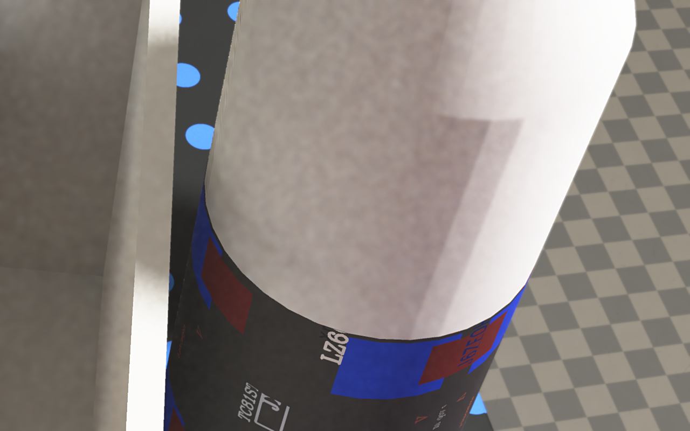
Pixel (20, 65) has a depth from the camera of 0.519 m.
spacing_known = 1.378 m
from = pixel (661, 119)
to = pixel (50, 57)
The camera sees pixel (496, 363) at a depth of 1.566 m.
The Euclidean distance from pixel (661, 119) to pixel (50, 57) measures 1.378 m.
